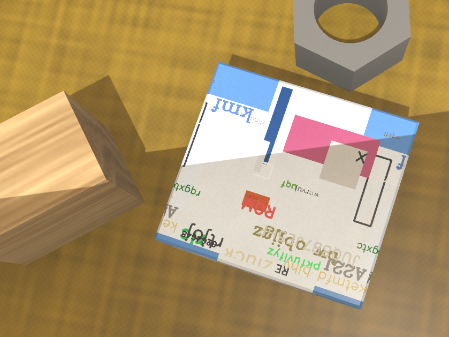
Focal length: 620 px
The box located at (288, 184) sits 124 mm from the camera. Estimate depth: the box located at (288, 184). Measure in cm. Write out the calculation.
Distance from the camera ≈ 12.4 cm (from the question)
Answer: 12.4 cm
